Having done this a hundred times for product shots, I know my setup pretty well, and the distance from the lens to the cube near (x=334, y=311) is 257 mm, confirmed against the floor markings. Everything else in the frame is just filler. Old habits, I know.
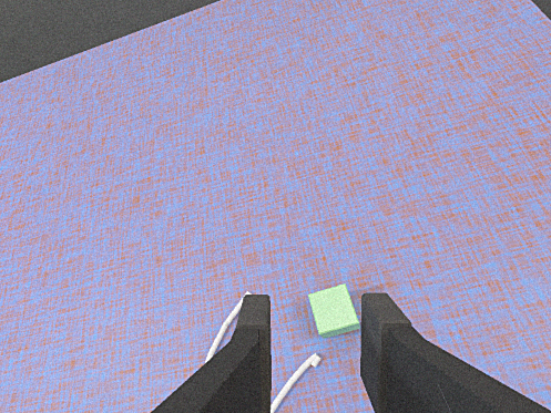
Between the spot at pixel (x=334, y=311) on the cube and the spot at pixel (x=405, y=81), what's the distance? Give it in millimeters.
269
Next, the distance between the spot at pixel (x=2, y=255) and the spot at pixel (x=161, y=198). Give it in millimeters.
213
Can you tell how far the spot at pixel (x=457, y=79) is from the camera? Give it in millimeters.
361
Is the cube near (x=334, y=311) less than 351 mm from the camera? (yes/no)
yes
